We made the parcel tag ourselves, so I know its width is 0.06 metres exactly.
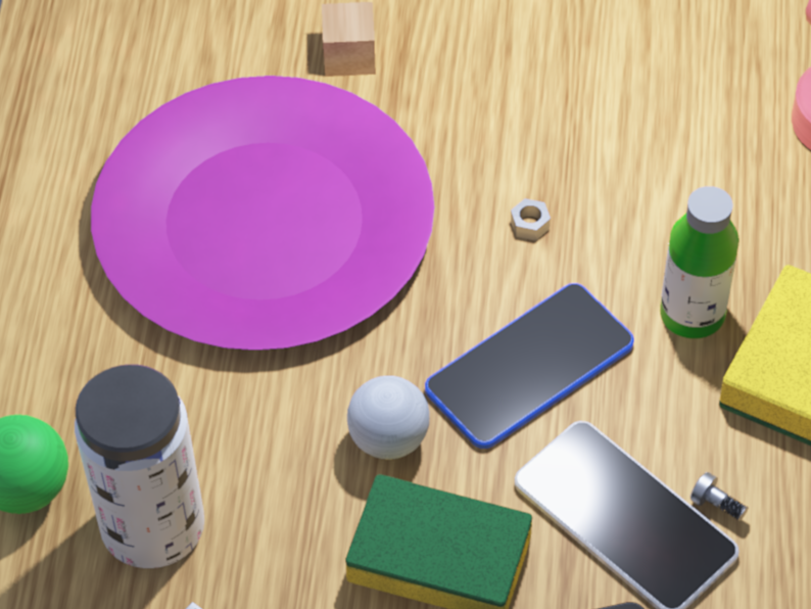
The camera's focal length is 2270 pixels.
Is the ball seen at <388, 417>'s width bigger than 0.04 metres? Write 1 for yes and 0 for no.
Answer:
1
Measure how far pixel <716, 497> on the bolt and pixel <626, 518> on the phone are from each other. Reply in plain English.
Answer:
They're about 0.06 metres apart.
